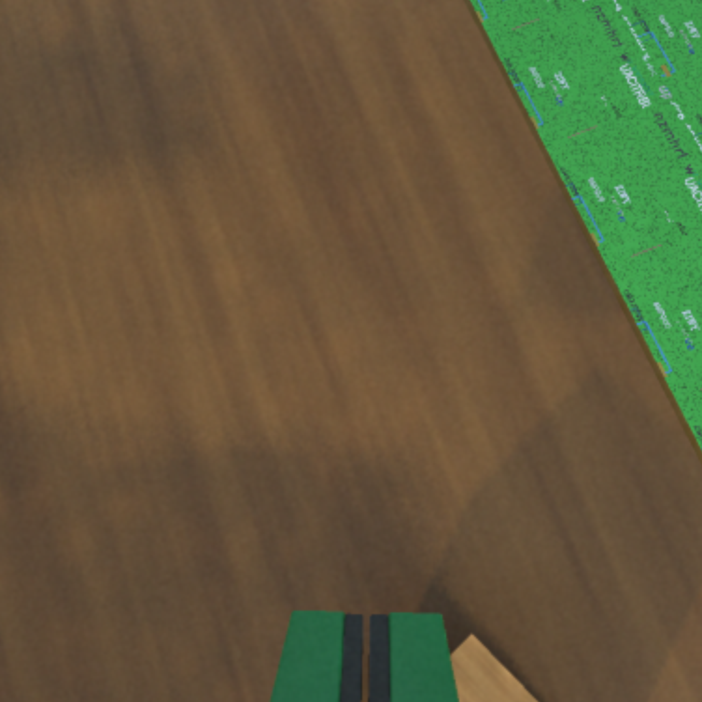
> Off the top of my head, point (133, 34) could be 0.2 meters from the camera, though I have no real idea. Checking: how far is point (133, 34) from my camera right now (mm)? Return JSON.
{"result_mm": 209}
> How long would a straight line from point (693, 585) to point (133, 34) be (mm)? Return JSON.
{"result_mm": 174}
